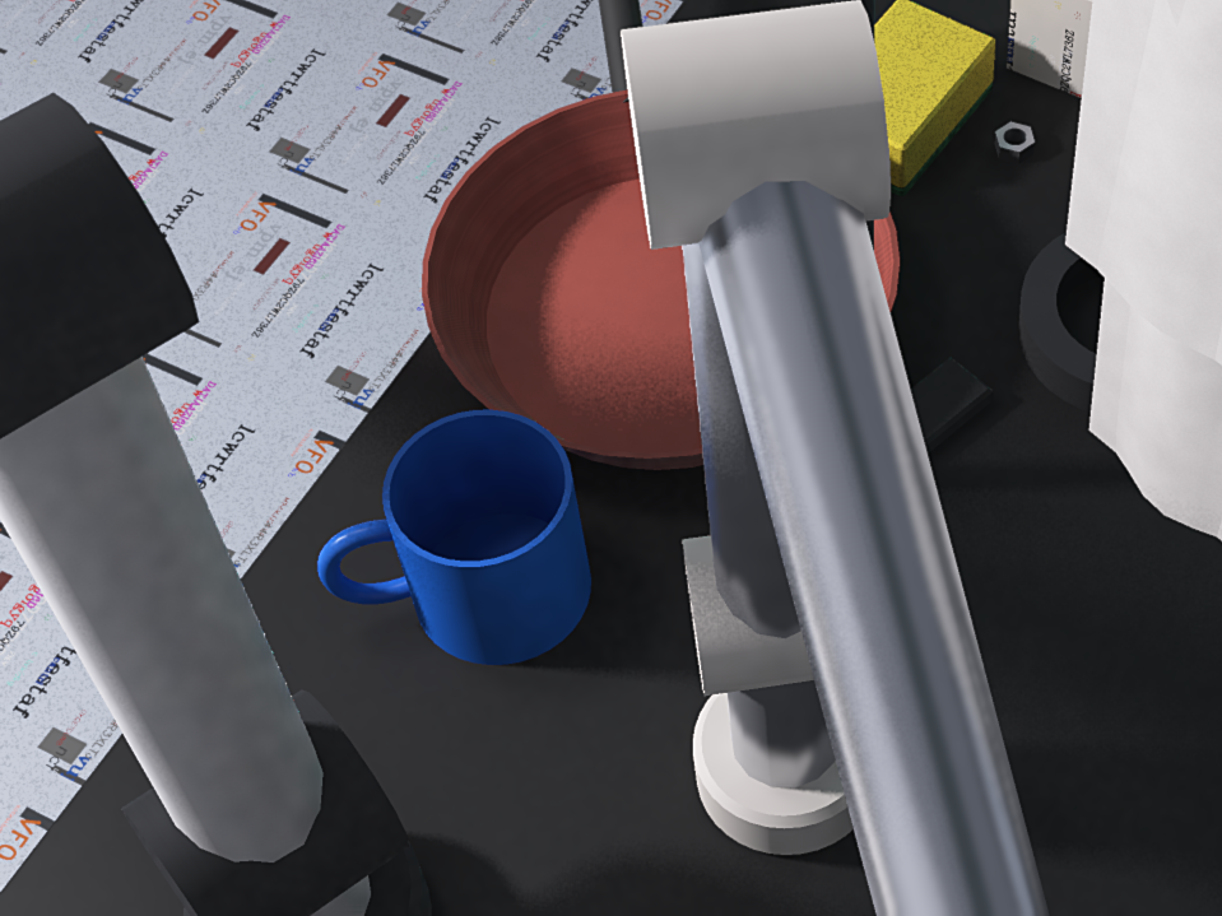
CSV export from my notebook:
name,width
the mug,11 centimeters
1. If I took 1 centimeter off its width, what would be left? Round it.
10 centimeters
